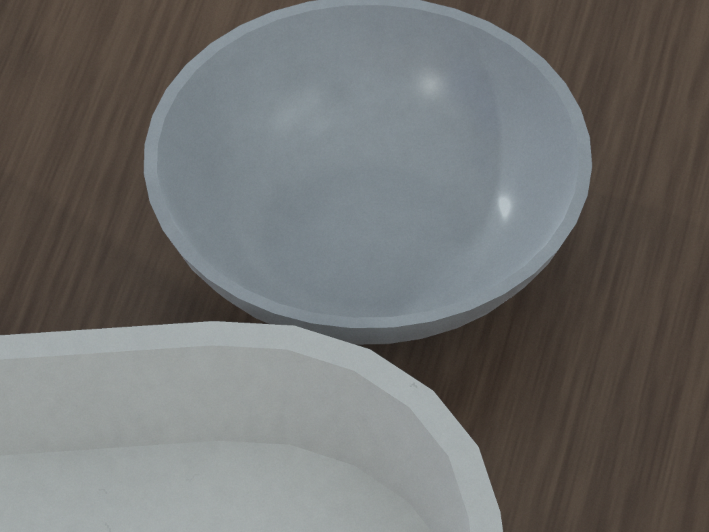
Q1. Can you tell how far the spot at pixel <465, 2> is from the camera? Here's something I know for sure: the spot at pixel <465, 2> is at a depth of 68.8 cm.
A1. That's given as 68.8 cm.

